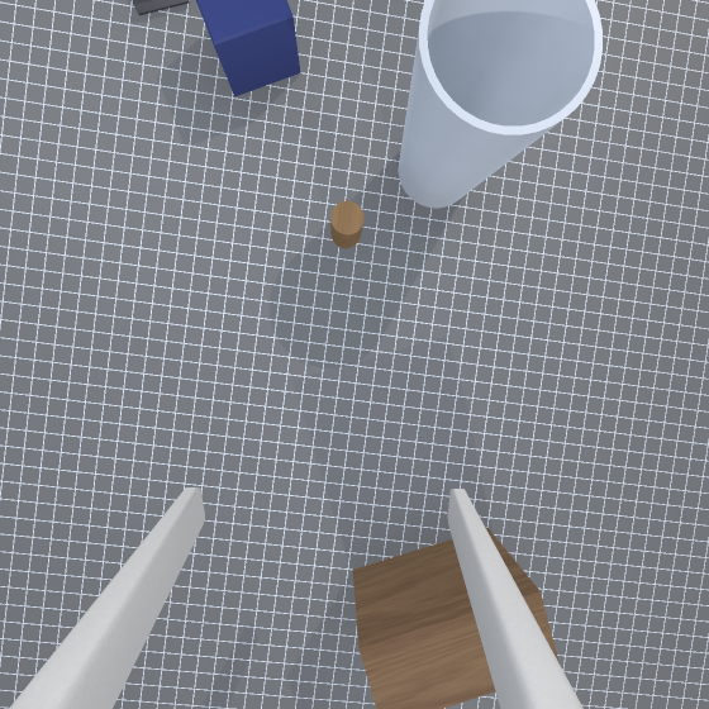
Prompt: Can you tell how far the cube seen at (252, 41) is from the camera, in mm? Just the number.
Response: 193

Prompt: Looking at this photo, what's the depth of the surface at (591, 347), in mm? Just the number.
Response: 243

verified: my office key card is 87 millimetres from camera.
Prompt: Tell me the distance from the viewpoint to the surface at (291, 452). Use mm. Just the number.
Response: 236

